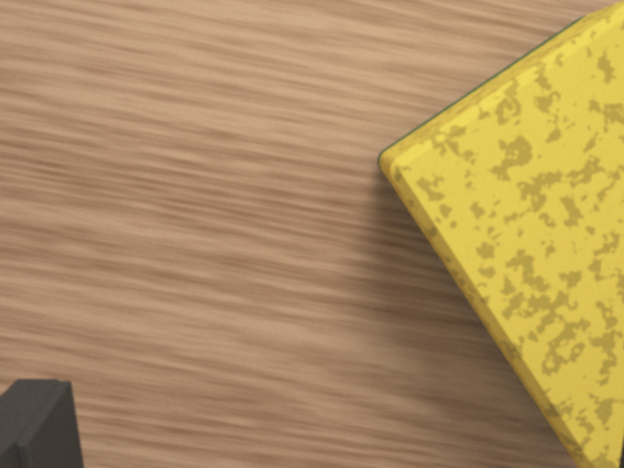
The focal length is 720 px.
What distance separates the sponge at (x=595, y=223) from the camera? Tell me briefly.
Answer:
Estimated at 0.142 meters.
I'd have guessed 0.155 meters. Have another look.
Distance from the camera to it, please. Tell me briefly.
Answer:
Maybe 0.142 meters.
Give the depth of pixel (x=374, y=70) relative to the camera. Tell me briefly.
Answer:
Approximately 0.176 meters.
